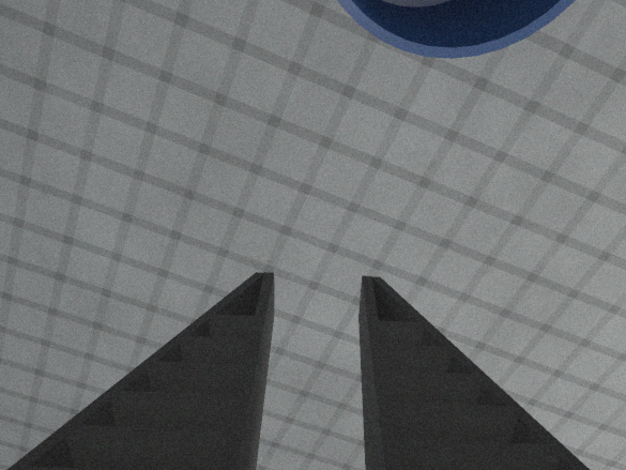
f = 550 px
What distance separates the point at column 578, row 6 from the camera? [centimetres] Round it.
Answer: 23 cm.
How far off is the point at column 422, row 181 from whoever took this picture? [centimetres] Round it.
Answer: 27 cm.
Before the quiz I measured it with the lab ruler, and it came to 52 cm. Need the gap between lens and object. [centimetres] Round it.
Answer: 52 cm.
